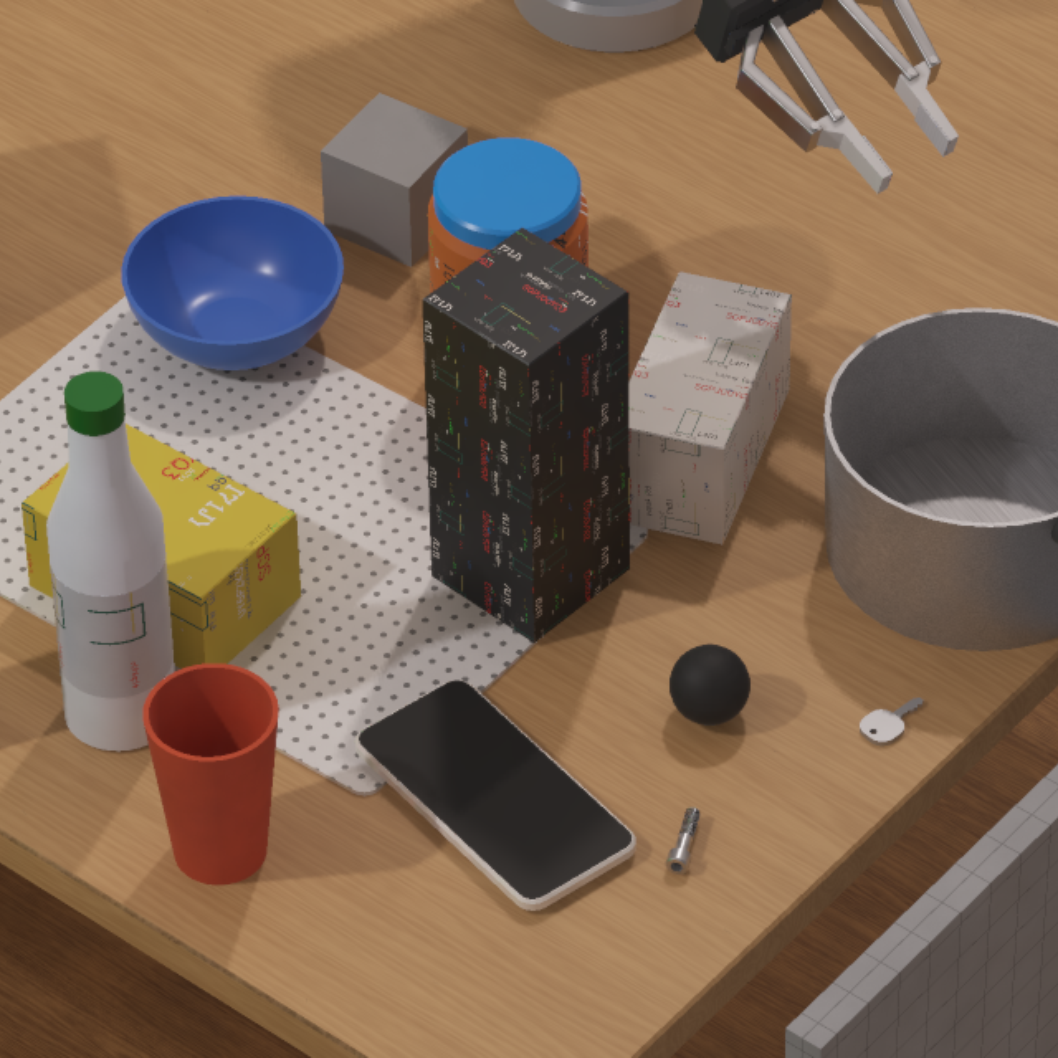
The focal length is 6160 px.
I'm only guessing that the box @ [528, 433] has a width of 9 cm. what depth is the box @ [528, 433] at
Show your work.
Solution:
Real size ~ 10.7 cm
Endpoints: (427, 435), (629, 435)
Size in the image = 629 - 427 = 202 px
Depth = focal length * real size / size in the image = 6160 * 10.7 / 202 = 326.3 cm
